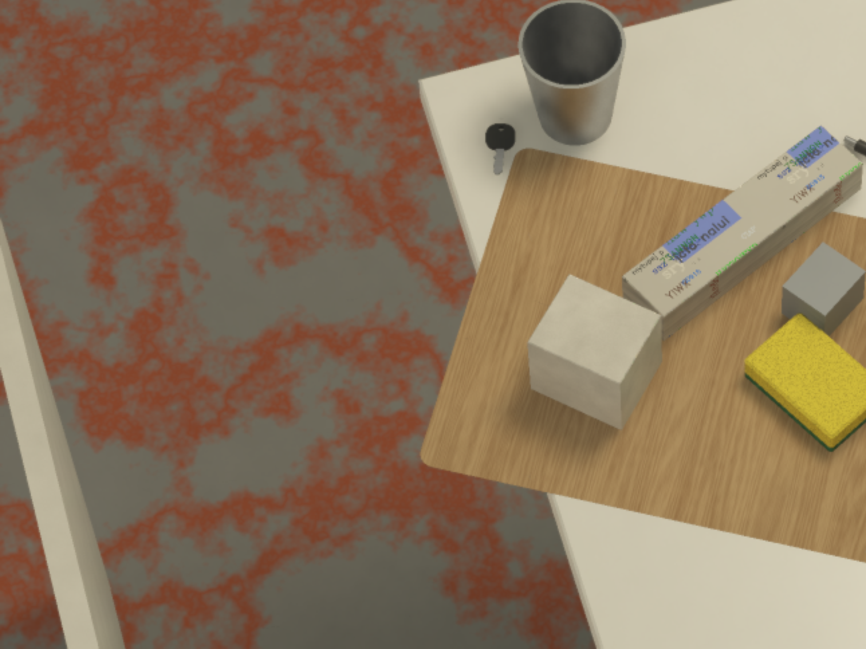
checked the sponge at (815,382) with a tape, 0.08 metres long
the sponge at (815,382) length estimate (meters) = 0.08
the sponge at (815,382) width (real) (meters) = 0.05
